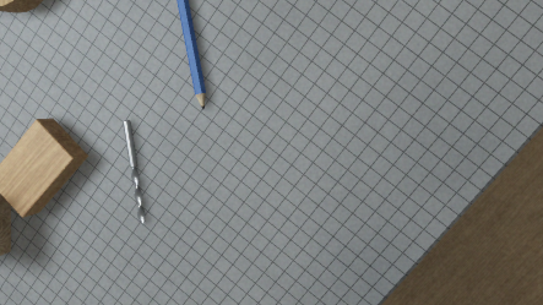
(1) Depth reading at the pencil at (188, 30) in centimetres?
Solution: 35 cm
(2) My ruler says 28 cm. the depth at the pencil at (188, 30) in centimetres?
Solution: 28 cm
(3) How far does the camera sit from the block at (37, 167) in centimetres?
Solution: 29 cm
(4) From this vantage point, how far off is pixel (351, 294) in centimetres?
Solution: 28 cm
